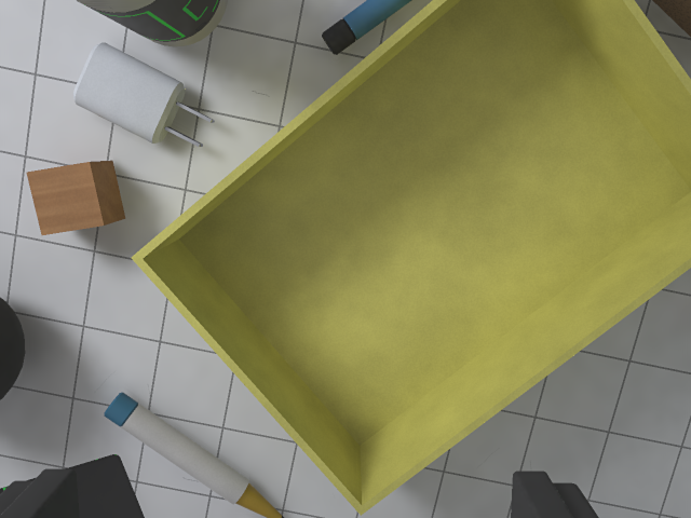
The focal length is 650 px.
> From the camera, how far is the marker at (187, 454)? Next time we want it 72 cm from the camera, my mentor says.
About 32.8 cm
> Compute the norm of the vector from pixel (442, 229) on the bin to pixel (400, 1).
About 10.7 cm
